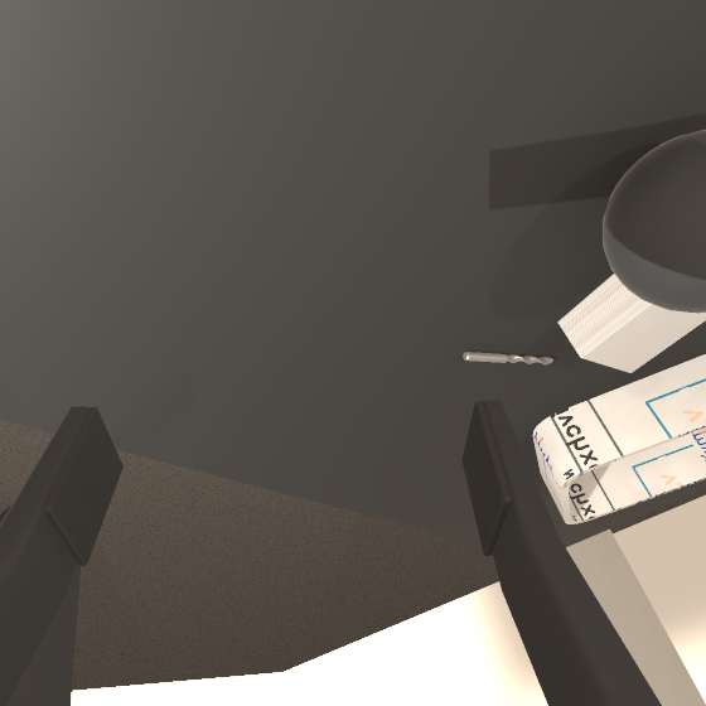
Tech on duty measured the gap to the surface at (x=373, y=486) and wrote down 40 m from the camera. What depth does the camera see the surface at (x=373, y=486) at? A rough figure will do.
About 40 cm, going by the photo. Is 40 m a typo?

